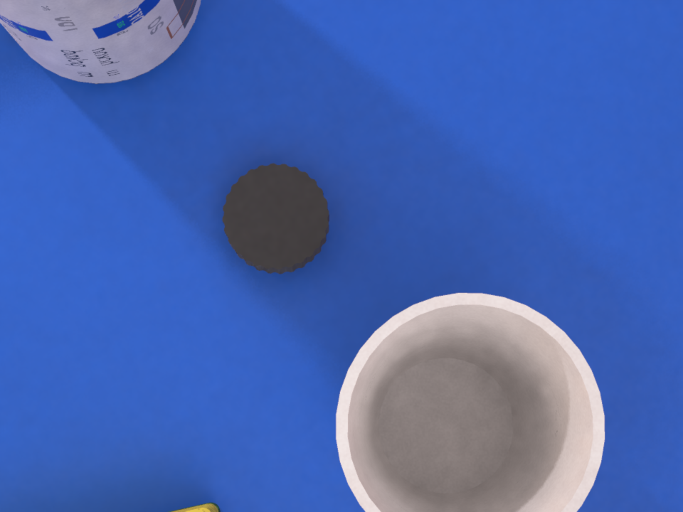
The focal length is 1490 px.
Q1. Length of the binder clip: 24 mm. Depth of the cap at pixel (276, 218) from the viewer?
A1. 465 mm

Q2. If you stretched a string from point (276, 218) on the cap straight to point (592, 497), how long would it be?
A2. 133 mm

